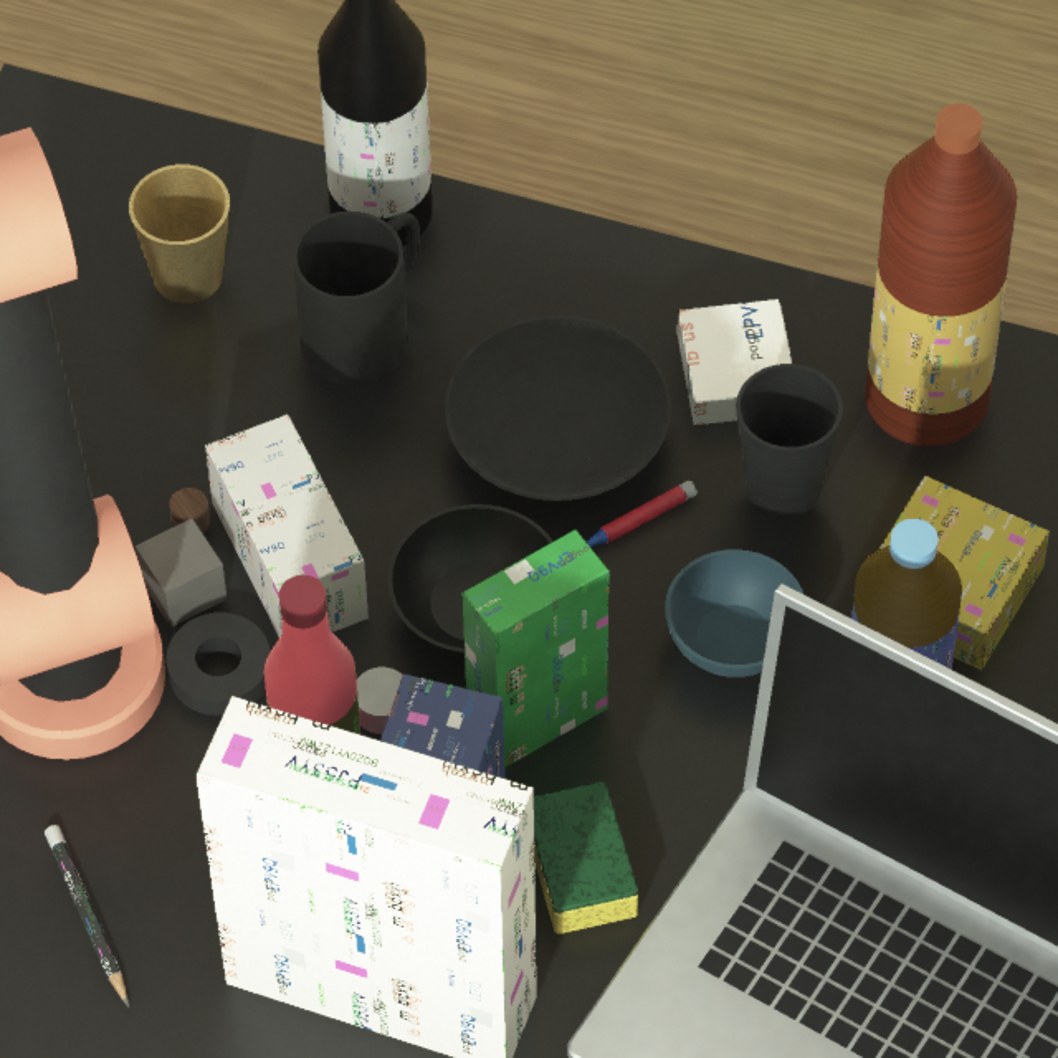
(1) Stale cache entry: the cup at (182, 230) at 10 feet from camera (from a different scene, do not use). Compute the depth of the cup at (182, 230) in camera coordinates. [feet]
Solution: approximately 10.4 feet
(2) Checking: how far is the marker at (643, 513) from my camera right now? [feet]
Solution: approximately 9.9 feet
